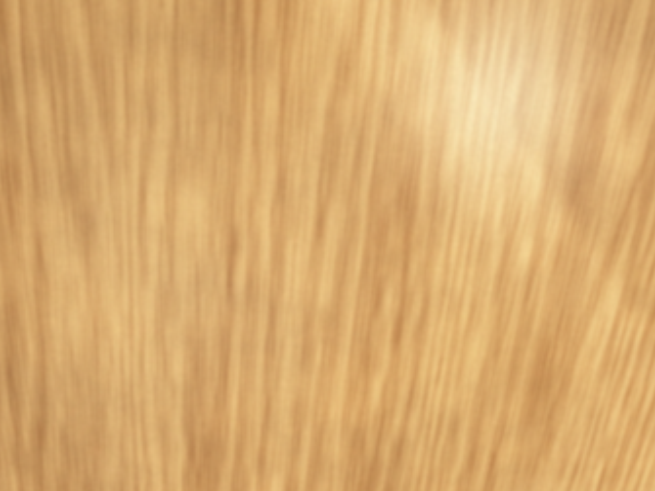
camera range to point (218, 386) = 13 inches
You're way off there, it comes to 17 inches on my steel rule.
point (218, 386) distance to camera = 17 inches
